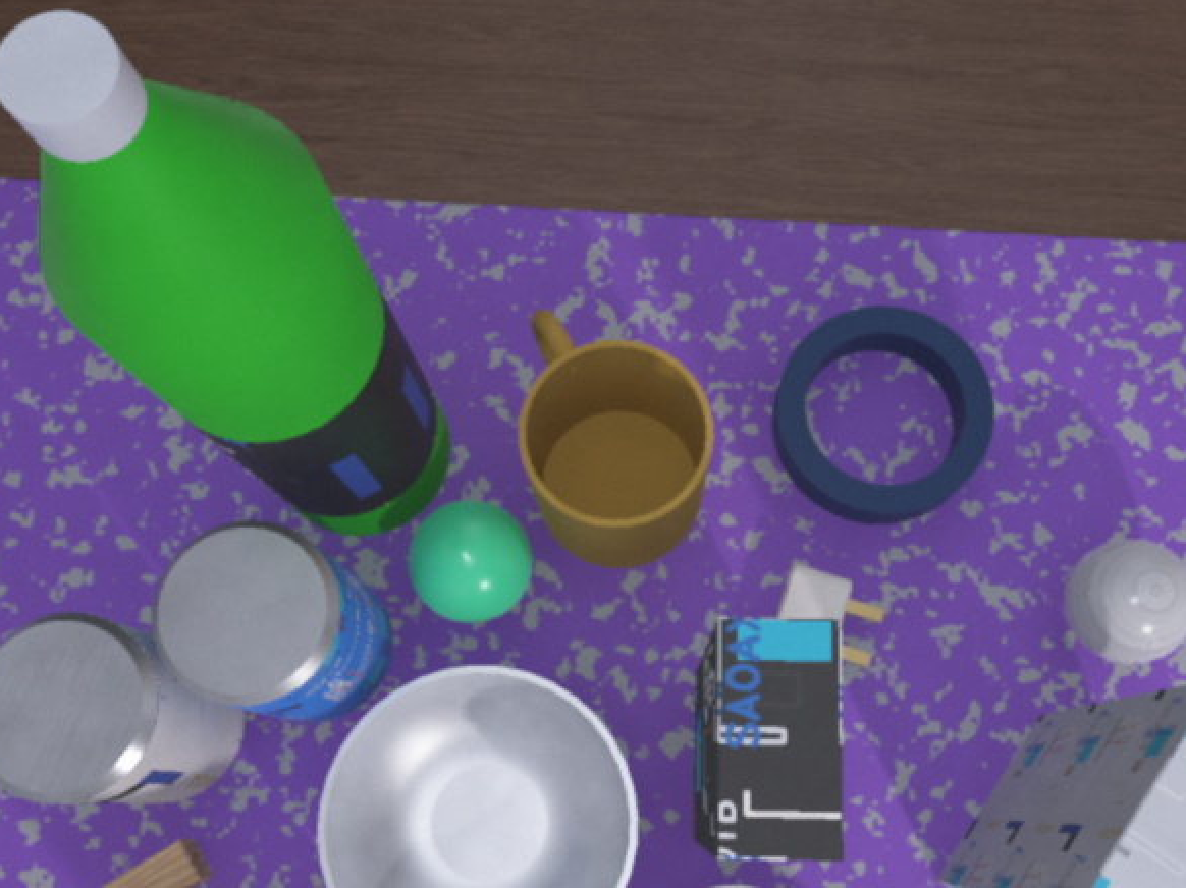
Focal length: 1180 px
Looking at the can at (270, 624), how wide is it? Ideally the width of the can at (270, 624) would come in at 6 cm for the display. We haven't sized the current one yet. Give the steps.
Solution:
Depth: about 45.9 cm
Edges: (252, 709), (296, 532)
Size in pixels = sqrt((296 - 252)^2 + (709 - 532)^2) = 182 px
Physical size = depth * size in pixels / focal length = 45.9 * 182 / 1180 = 7.1 cm
